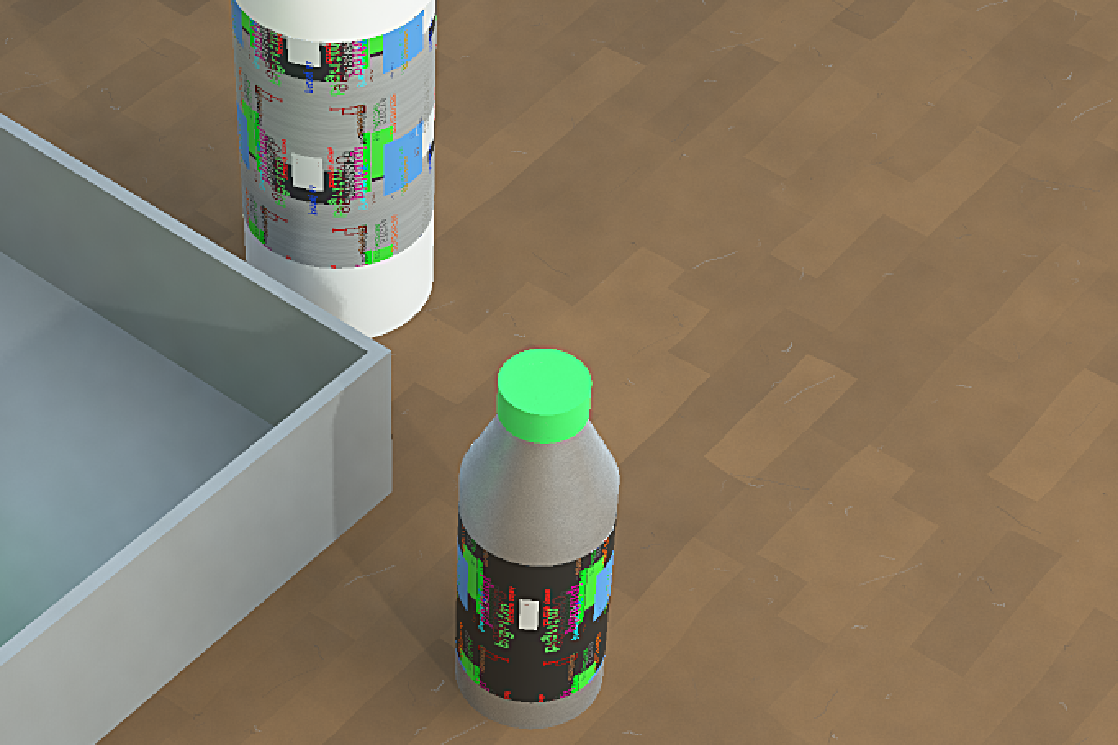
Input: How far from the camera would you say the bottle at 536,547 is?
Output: About 897 millimeters
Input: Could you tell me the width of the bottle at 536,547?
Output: About 51 millimeters
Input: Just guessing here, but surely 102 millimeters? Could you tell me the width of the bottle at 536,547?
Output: About 51 millimeters
